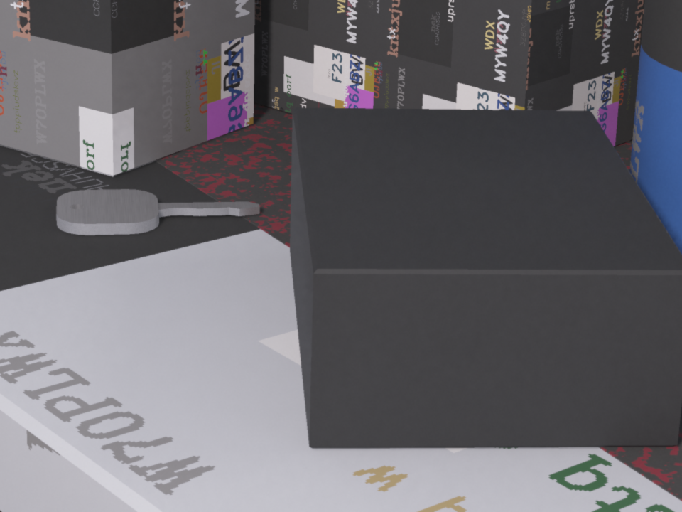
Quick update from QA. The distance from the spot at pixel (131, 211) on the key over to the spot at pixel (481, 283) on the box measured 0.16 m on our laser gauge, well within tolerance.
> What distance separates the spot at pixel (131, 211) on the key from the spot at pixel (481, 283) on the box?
0.16 m
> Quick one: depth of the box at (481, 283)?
0.38 m
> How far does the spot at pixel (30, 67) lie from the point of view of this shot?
0.556 m
